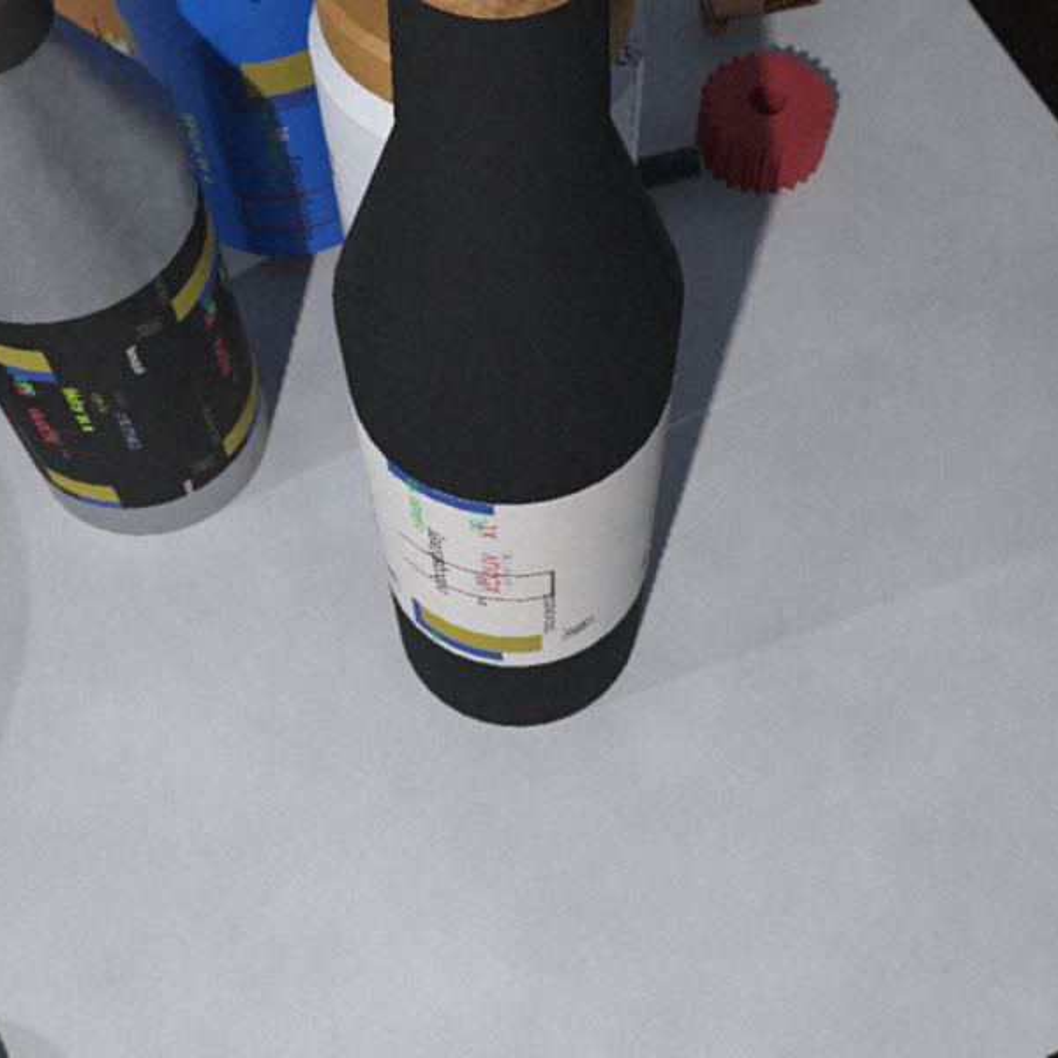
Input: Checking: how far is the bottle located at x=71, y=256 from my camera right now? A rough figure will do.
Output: 0.3 meters.
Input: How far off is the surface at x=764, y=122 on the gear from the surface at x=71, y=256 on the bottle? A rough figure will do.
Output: 0.21 meters.
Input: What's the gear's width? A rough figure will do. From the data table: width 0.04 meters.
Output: 0.04 meters.
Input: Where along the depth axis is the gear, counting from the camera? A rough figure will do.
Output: 0.47 meters.
